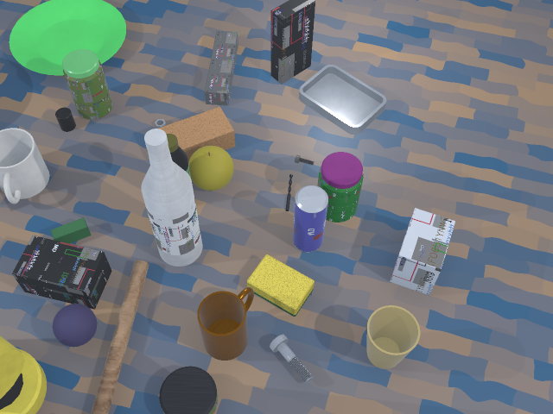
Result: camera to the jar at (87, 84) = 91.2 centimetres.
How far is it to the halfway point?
45.6 centimetres
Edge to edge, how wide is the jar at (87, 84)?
approx. 5.2 centimetres
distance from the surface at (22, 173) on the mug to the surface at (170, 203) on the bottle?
approx. 26 centimetres
